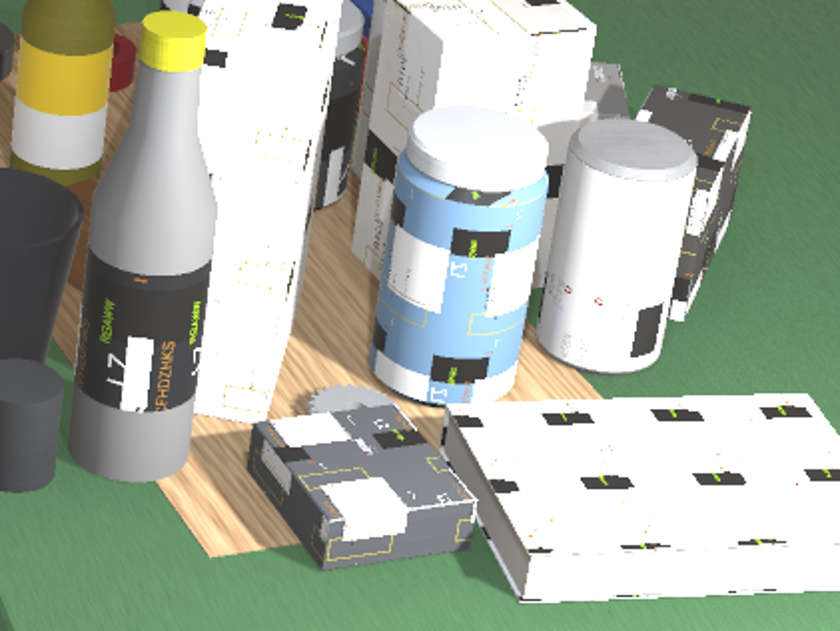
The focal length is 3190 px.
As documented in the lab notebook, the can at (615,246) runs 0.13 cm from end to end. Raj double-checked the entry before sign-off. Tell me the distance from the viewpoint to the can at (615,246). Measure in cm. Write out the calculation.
0.13 cm can't be right, so I'll go by the picture.
True size ≈ 13.5 cm
Edge pixels: (590, 372), (639, 120)
Size in the image = √((639 - 590)² + (372 - 120)²) = 257 px
Depth = focal length × true size / size in the image = 3190 × 13.5 / 257 = 167.6 cm
